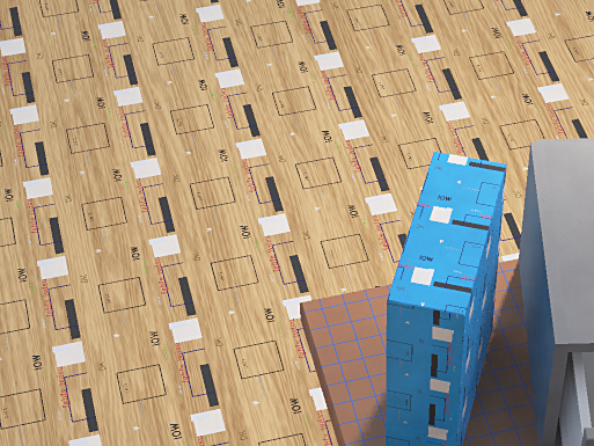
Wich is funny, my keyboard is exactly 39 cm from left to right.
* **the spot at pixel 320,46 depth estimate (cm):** 270
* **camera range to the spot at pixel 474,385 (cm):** 139
